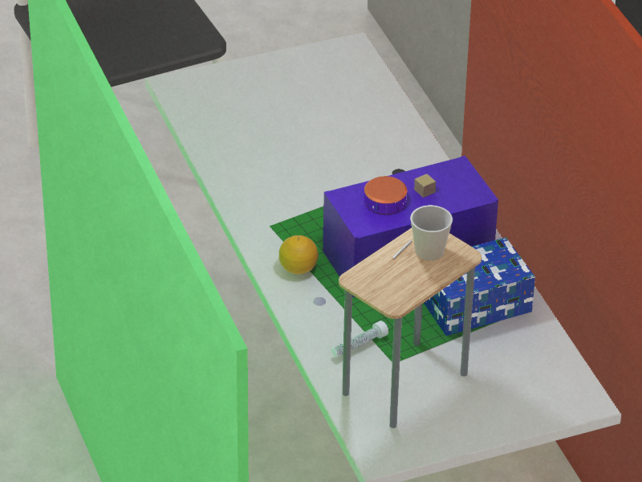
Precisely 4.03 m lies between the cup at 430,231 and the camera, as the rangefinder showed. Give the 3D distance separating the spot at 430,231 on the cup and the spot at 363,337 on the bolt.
~0.34 m.
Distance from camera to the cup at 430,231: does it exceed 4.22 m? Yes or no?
No.
